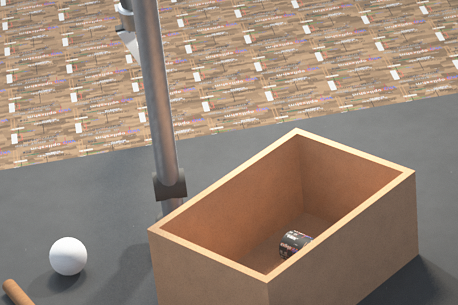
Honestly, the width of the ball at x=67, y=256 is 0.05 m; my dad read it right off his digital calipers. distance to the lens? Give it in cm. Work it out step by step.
Physical size: about 5.0 cm, as given
Edge pixels: (49, 256), (86, 256)
Apparent size = 86 - 49 = 37 px
Focal length: about 1560 px
Depth = focal length * physical size / apparent size = 1560 * 5.0 / 37 = 210.8 cm
